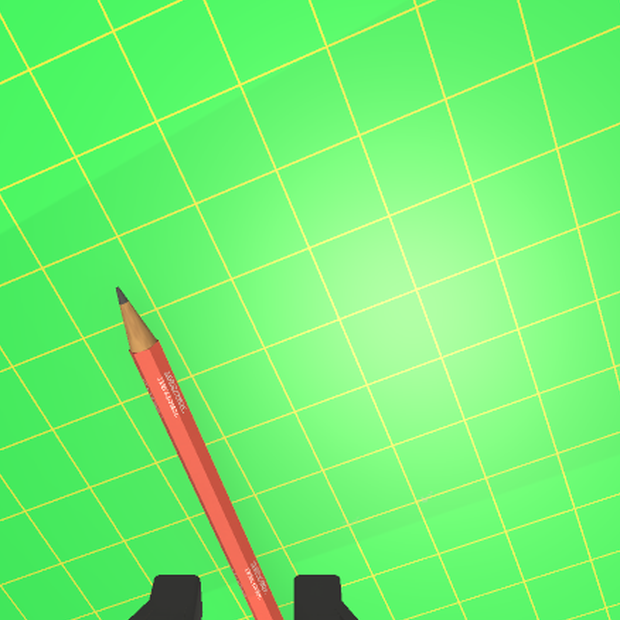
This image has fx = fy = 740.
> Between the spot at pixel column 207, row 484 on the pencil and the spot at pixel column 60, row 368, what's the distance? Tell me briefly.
About 4.5 centimetres apart.
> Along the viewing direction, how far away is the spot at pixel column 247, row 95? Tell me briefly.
Close to 15.1 centimetres.
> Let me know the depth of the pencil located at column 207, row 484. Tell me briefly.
About 17.9 centimetres from the camera.
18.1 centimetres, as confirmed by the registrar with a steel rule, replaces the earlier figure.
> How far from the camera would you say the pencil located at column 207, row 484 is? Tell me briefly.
The stated value is 18.1 centimetres.
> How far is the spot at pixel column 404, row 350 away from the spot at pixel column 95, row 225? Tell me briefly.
It comes to 7.7 centimetres.
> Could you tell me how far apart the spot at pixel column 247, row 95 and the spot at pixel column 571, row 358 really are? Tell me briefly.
It comes to 9.8 centimetres.
